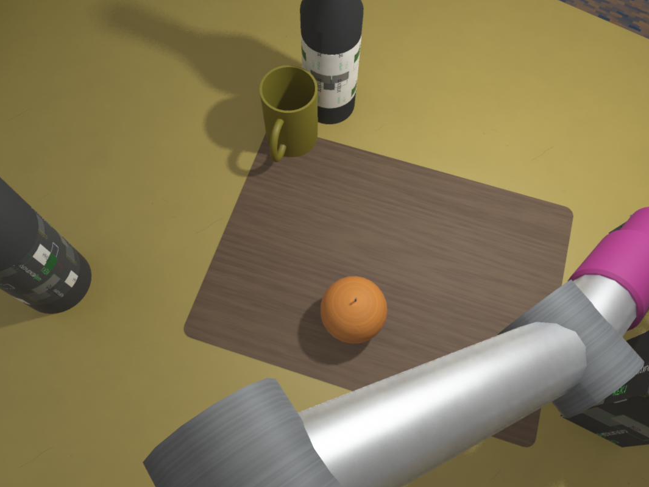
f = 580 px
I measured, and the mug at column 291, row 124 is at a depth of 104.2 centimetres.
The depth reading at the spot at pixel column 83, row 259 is 103.4 centimetres.
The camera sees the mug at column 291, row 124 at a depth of 104.2 centimetres.
